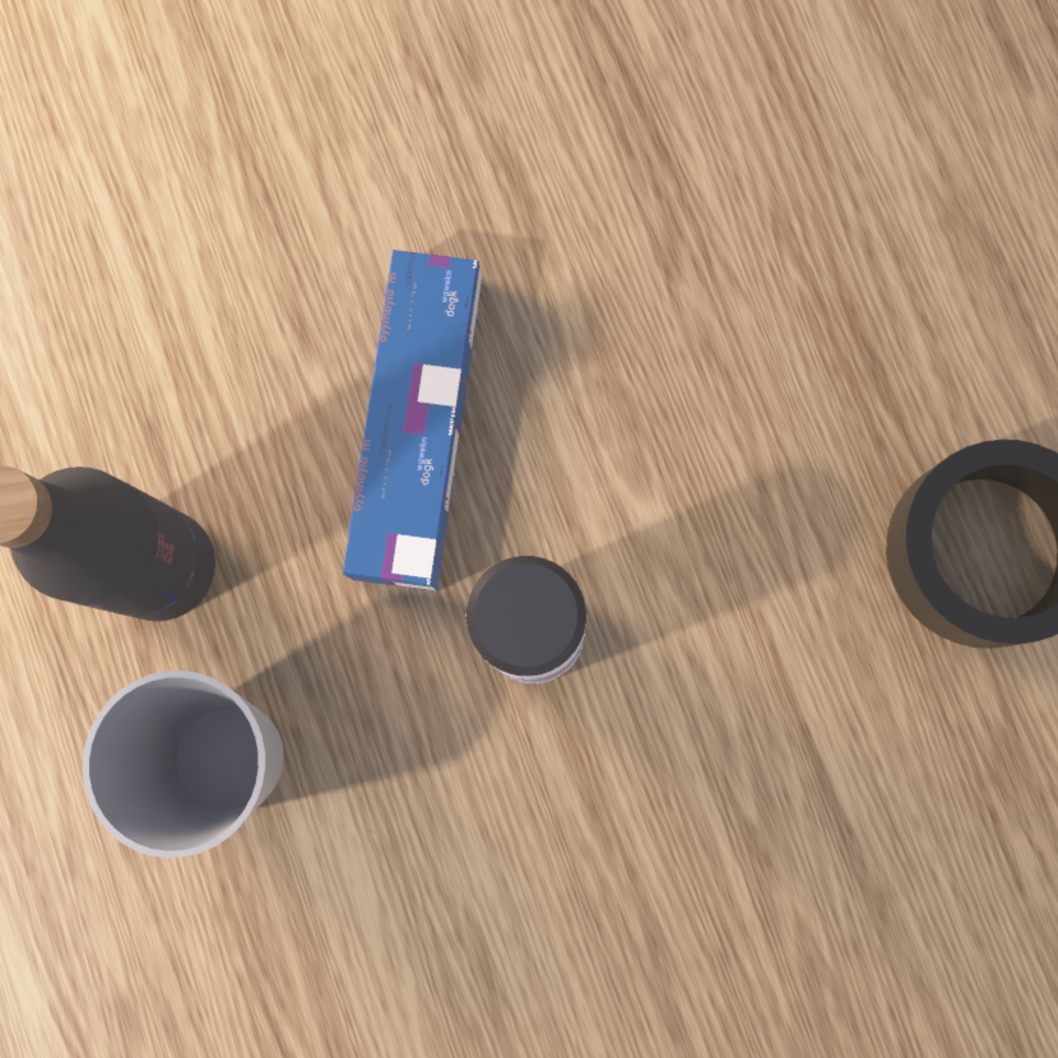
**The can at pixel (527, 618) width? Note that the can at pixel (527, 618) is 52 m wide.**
I think there's been a mix-up: it looks like 52 mm, not 52 m.

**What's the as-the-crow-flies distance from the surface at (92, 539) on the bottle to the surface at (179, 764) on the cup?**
Around 192 mm.

